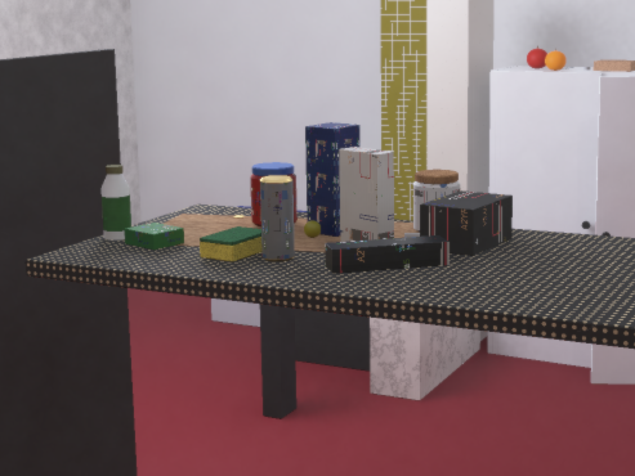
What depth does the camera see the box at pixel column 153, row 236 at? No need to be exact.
2 m
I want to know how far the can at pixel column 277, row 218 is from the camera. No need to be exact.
1.9 m
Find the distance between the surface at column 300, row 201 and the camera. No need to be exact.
5.1 m
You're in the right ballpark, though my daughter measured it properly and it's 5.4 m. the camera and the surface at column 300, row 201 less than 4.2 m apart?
No
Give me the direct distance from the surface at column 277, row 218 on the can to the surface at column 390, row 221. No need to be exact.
0.2 m
